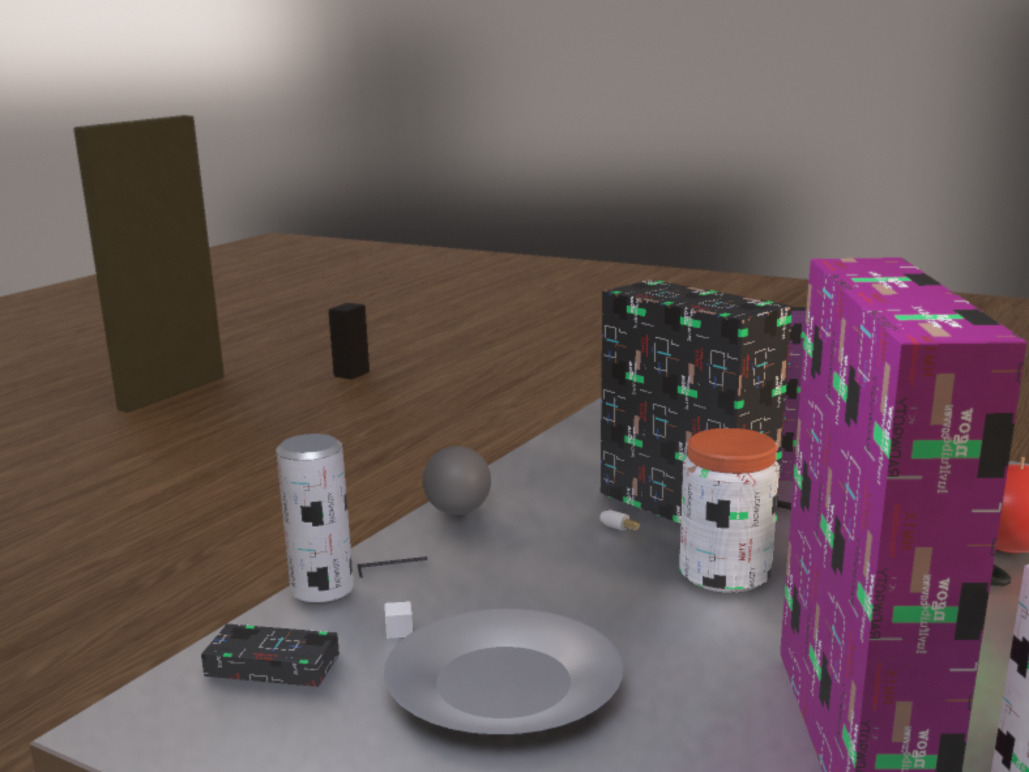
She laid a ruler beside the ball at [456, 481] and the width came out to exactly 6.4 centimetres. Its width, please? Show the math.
True size = 6.4 cm (from the question)
There's nothing to calculate: the width is 6.4 cm.
